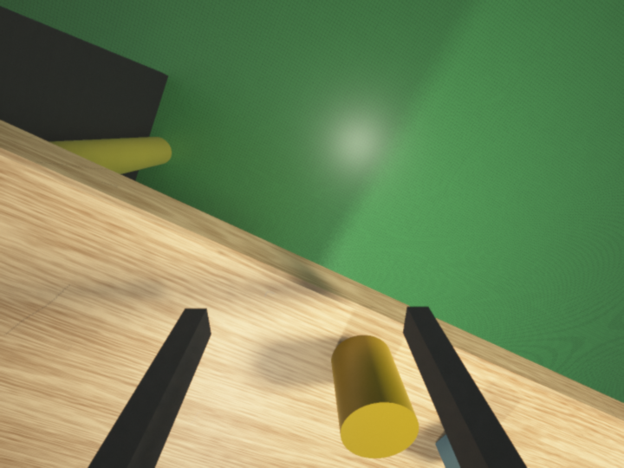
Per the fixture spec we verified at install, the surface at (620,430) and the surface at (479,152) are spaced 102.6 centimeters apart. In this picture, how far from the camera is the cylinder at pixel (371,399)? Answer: The camera is 11.1 centimeters from the cylinder at pixel (371,399).
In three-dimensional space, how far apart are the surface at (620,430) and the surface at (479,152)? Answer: 102.6 centimeters
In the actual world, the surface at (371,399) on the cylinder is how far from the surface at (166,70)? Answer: I get 109.4 centimeters.
